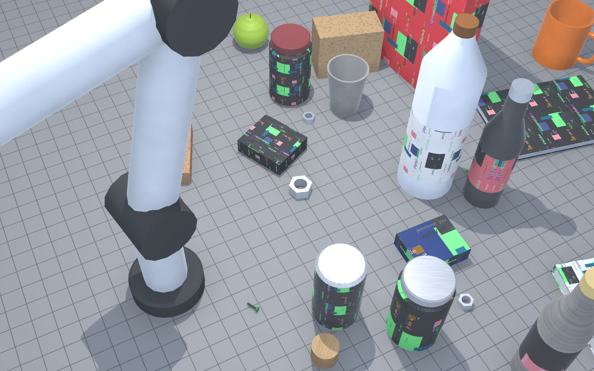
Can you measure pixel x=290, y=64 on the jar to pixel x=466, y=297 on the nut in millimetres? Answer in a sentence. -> The vector from pixel x=290, y=64 on the jar to pixel x=466, y=297 on the nut has a length of 457 mm.
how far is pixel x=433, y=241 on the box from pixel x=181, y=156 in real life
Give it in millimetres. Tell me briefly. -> Straight-line distance, pixel x=433, y=241 on the box to pixel x=181, y=156: 417 mm.
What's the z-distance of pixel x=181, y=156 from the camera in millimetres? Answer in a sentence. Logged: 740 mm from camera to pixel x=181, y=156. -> The distance from the camera to pixel x=181, y=156 is 740 mm.
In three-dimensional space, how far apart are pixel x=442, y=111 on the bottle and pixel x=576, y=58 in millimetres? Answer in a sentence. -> Taking depth into account, pixel x=442, y=111 on the bottle and pixel x=576, y=58 are 475 mm apart.
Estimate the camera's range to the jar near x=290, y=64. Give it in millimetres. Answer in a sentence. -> Relative to the camera, the jar near x=290, y=64 sits at a depth of 1100 mm.
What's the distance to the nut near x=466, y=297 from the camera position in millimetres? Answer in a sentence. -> In camera coordinates, the nut near x=466, y=297 has a depth of 949 mm.
